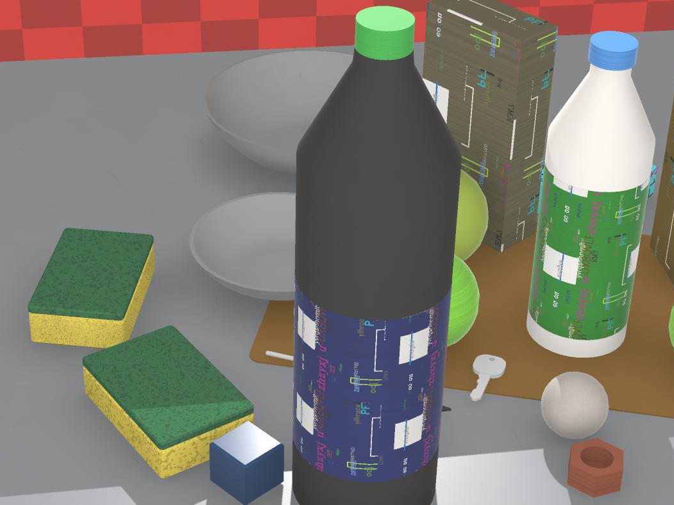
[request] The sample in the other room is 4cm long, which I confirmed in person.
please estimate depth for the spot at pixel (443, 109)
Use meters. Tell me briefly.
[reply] About 1.167 meters.
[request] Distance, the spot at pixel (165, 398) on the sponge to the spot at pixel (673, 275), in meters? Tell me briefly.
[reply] About 0.398 meters apart.
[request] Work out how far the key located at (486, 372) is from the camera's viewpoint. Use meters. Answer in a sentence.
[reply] It's 1.053 meters away.
